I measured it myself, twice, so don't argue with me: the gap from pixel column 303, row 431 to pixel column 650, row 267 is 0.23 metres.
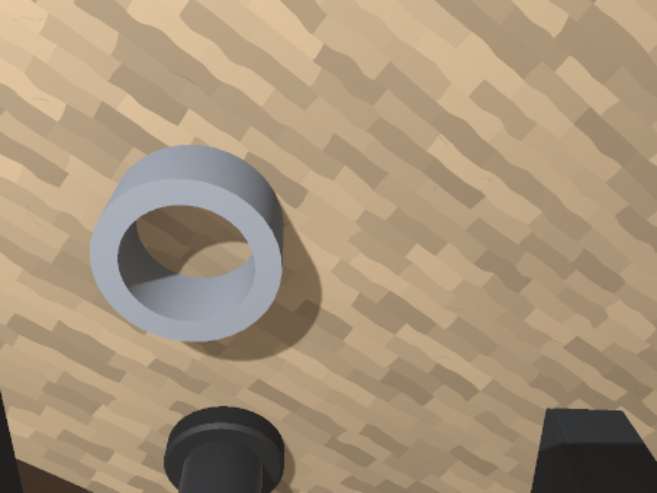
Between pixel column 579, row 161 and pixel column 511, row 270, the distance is 0.069 metres.
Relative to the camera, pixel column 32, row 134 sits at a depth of 0.328 metres.
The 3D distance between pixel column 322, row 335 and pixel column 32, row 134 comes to 0.188 metres.
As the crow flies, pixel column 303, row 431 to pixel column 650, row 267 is 0.23 metres.
